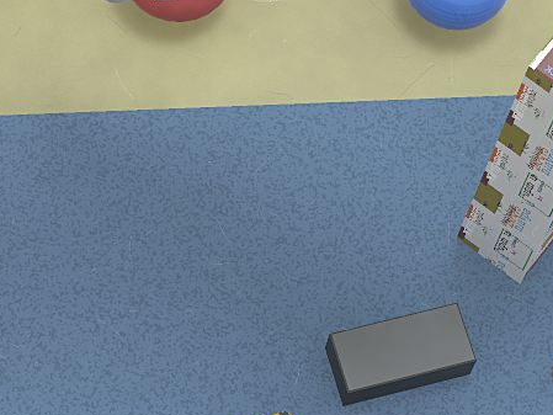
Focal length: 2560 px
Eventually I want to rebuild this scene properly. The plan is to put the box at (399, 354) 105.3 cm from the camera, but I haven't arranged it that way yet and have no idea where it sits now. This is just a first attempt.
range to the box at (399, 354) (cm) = 122.6
